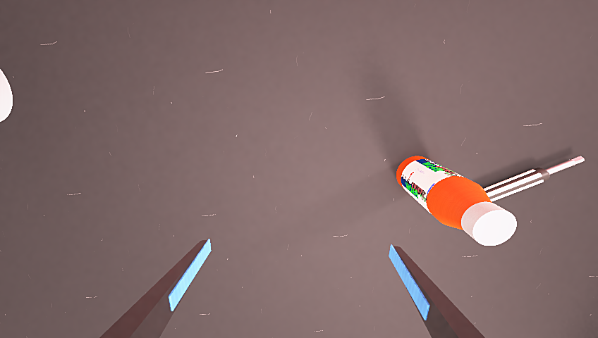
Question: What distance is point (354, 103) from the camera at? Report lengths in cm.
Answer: 25.7 cm.

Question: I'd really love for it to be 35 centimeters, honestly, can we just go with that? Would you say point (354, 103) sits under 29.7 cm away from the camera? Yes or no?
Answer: Yes.

